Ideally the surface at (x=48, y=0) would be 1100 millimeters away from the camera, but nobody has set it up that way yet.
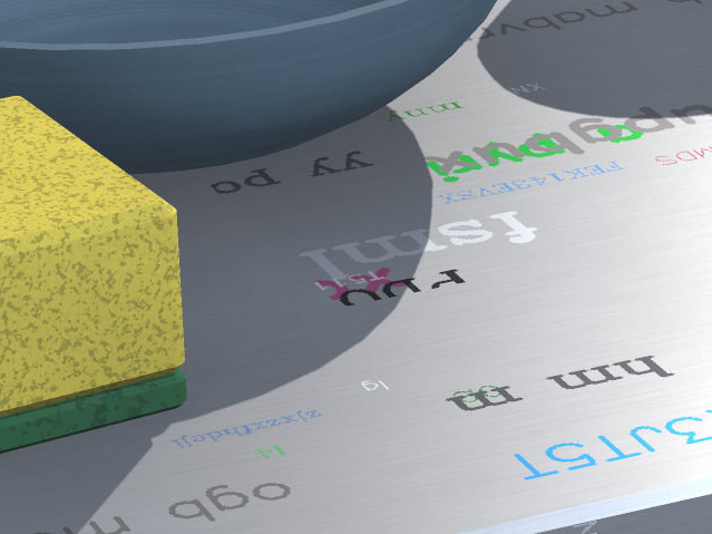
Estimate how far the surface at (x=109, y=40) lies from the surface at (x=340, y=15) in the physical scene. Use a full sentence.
As the crow flies, the surface at (x=340, y=15) to the surface at (x=109, y=40) is 109 millimeters.

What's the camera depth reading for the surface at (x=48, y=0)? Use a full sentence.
The range from the camera to the surface at (x=48, y=0) is 905 millimeters.

